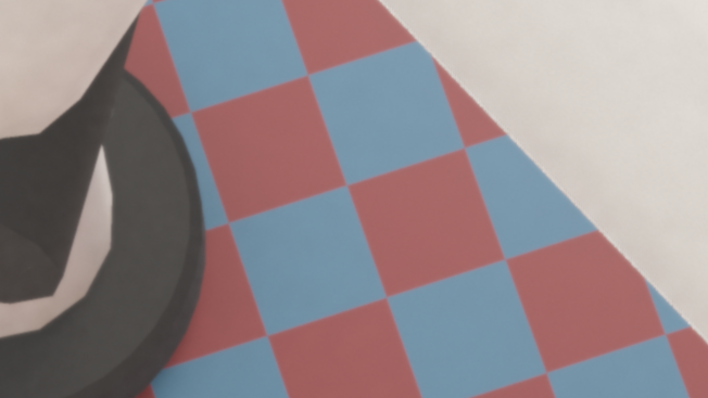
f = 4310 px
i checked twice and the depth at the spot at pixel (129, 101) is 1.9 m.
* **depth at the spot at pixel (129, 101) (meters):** 1.9
